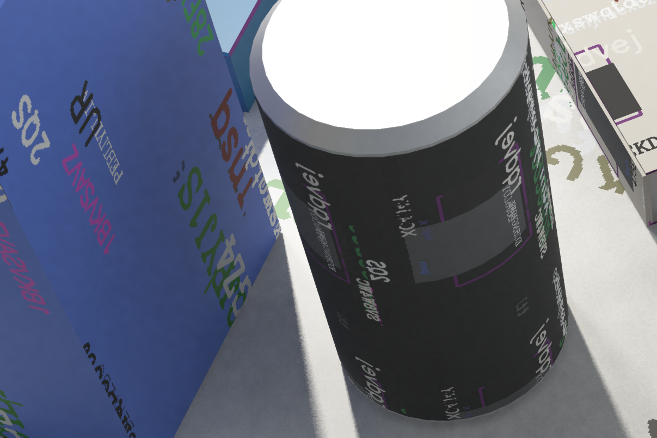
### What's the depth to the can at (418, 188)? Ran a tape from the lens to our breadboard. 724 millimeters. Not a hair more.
422 millimeters.

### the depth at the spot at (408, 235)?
435 millimeters.

